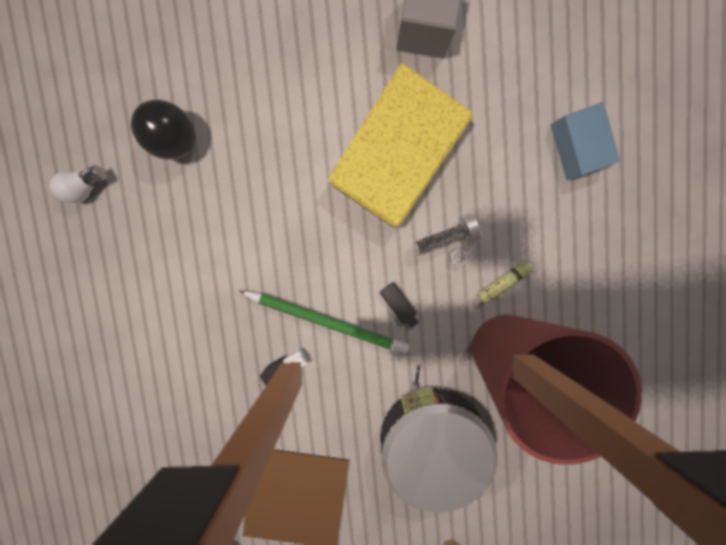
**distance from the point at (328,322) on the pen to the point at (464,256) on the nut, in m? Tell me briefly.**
0.116 meters or so.

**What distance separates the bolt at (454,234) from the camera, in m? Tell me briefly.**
0.238 meters, roughly.

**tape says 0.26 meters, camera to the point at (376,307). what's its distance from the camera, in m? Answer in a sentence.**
The camera is 0.26 meters from the point at (376,307).

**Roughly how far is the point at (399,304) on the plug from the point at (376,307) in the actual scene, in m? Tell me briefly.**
Straight line: 0.019 meters.

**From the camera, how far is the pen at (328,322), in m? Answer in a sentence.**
It's 0.253 meters away.

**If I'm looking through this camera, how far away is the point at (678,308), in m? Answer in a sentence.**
The depth is 0.257 meters.

